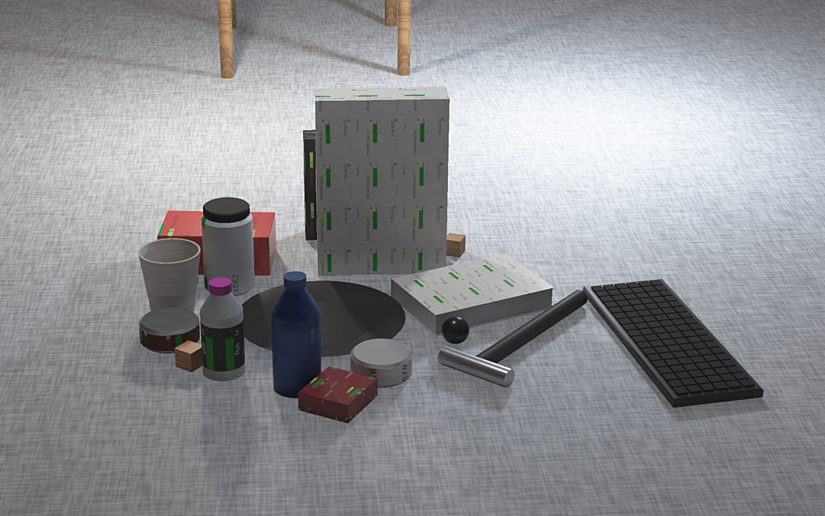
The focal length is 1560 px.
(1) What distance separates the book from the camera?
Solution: Approx. 231 cm
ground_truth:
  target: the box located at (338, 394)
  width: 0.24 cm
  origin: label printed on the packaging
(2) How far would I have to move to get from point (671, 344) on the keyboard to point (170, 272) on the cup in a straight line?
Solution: Approx. 72 cm
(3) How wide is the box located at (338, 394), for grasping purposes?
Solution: I think there's been a mix-up: it looks like 9 cm, not 0.24 cm.
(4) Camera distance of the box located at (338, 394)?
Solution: Approx. 204 cm
